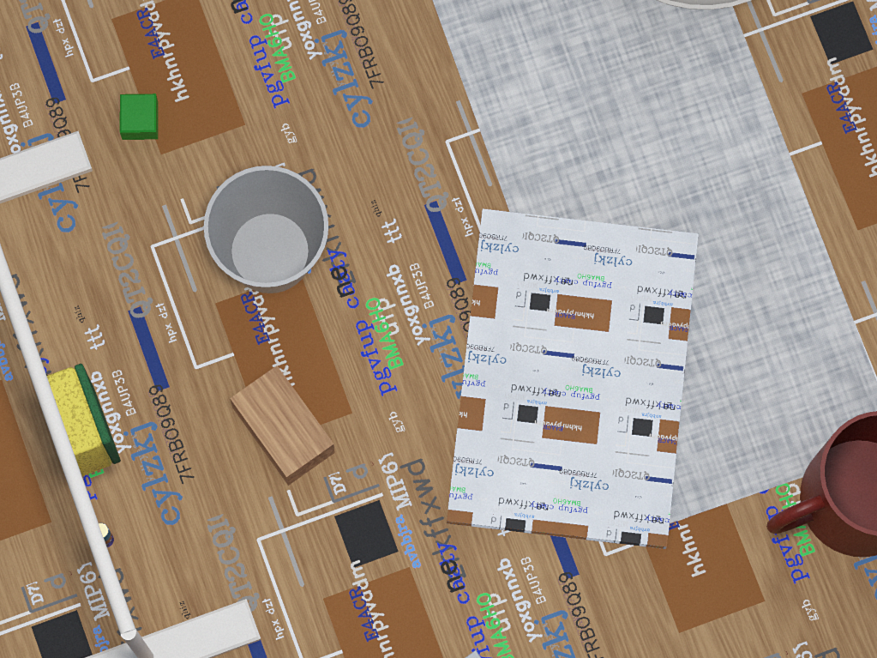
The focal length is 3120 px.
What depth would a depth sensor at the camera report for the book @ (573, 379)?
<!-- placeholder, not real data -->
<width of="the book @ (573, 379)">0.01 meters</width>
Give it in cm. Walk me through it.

Real size ≈ 15.6 cm
Opposite edges: (465, 366), (681, 391)
Apparent size = √((681 − 465)² + (391 − 366)²) = 217 px
Distance from the camera = focal length × real size ÷ apparent size = 3120 × 15.6 ÷ 217 = 224.3 cm
